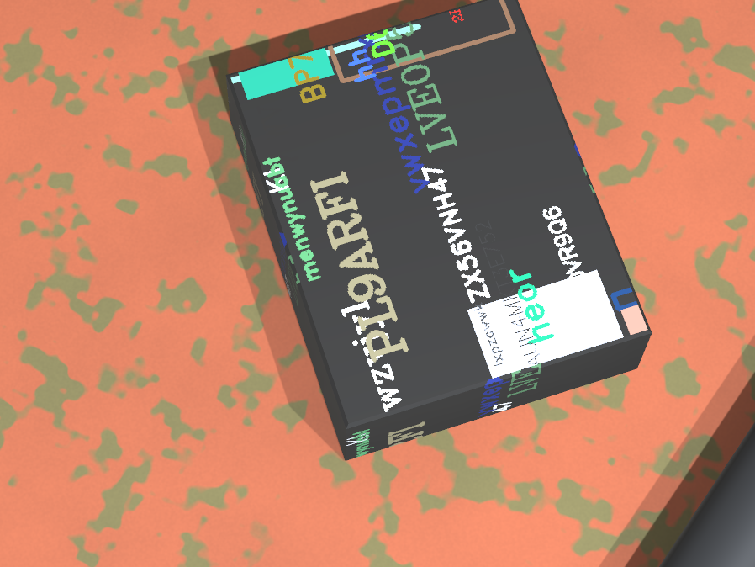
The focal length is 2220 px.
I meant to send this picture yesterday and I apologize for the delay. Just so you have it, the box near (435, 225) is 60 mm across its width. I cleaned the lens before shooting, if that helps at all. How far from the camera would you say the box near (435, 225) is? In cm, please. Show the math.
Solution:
Actual size = 6.0 cm (as stated)
Opposite edges: (282, 272), (585, 169)
Size in pixels = √((585 − 282)² + (272 − 169)²) = 320 px
Depth = focal length × actual size / size in pixels = 2220 × 6.0 / 320 = 41.6 cm
